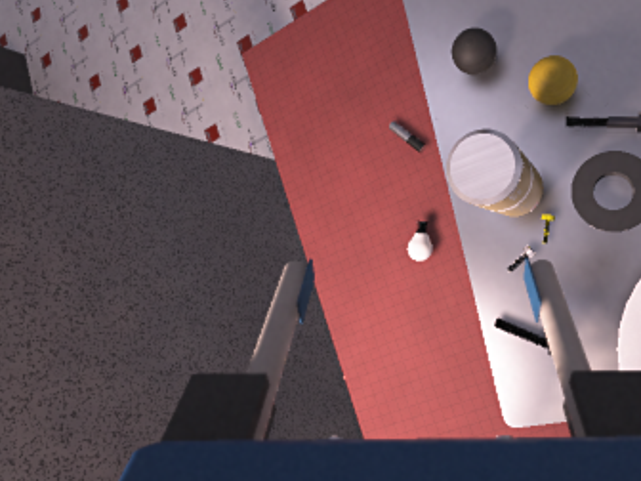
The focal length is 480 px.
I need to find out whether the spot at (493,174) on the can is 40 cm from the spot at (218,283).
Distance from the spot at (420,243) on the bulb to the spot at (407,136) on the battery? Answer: about 10.9 cm
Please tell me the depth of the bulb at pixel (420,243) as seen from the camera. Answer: about 44.6 cm
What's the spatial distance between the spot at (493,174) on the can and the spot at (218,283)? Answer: about 49.5 cm
